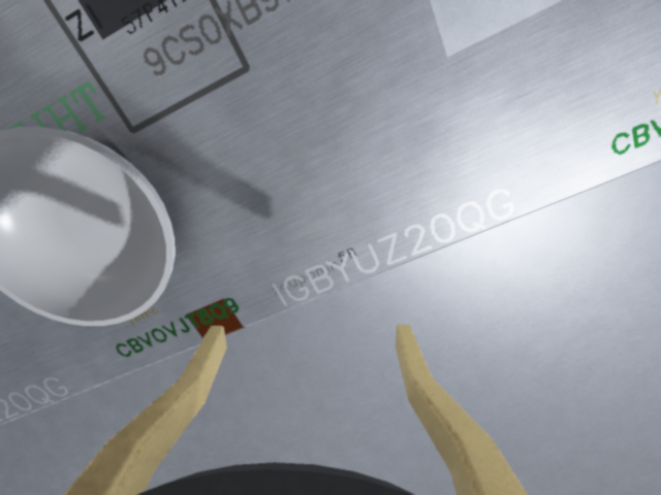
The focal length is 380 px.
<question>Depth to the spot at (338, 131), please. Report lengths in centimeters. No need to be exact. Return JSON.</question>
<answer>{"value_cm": 17}</answer>
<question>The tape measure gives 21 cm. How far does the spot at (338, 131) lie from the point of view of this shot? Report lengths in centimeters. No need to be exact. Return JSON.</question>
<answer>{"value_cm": 21}</answer>
